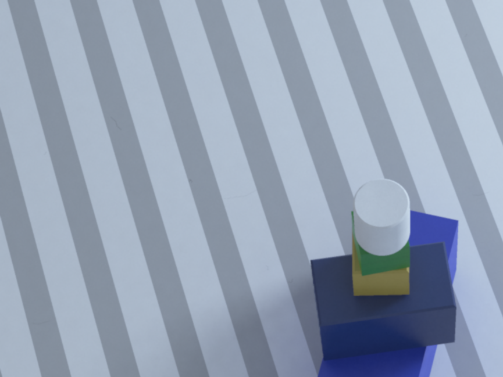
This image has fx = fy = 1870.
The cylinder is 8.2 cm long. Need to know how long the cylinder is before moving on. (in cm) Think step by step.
True size = 8.2 cm (your figure)
Answer: 8.2 cm
